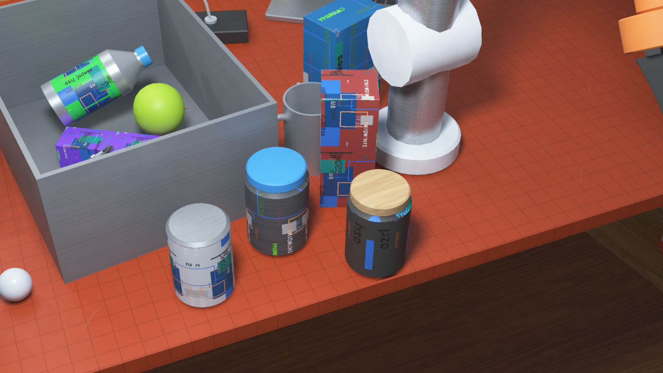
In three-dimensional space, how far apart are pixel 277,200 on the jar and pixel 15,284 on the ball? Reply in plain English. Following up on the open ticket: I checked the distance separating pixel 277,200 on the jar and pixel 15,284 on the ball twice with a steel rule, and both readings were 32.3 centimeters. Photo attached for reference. It's 32.3 centimeters, as stated.
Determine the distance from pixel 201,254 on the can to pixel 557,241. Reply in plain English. I get 158.2 centimeters.
